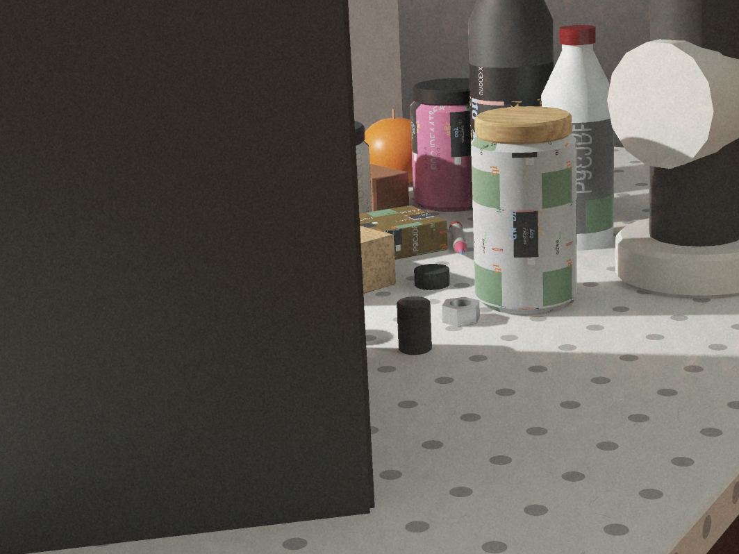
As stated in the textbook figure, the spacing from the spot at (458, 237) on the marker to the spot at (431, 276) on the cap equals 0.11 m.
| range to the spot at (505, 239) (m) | 0.99 |
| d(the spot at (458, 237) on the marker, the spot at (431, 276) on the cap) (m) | 0.11 |
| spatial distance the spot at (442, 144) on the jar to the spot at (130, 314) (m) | 0.65 |
